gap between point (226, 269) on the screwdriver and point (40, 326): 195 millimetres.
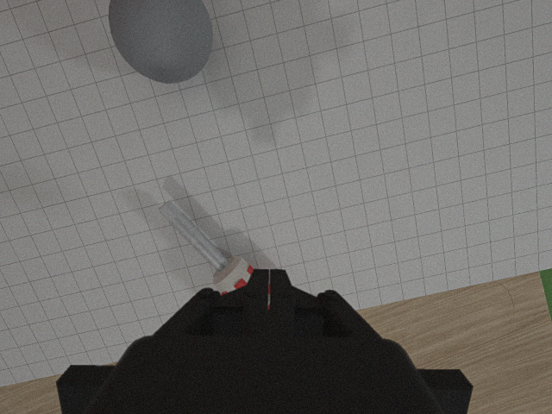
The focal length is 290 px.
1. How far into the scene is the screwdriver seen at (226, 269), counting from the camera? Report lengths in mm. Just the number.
227
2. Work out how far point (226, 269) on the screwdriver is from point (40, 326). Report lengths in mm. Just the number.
195
